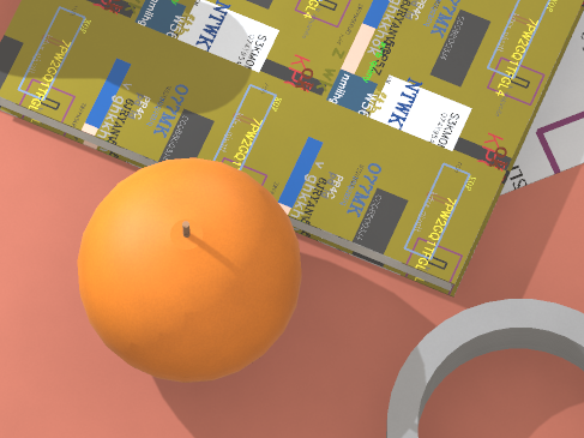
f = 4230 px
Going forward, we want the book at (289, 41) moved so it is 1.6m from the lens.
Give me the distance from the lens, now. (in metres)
About 1.59m.
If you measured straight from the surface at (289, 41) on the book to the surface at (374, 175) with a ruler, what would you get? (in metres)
It's about 0.06m.
